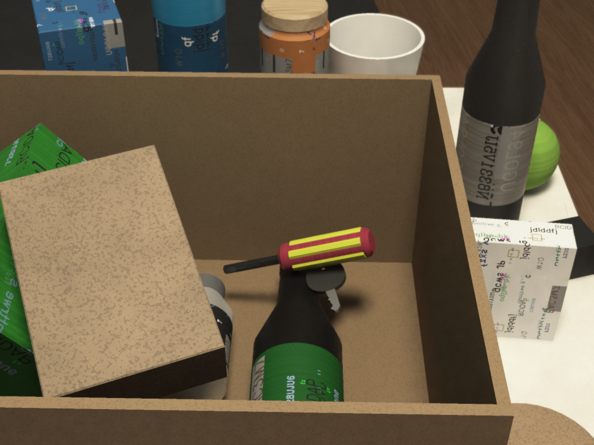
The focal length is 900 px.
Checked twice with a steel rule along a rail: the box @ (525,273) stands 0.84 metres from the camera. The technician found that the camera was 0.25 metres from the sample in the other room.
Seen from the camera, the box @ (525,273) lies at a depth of 0.84 metres.
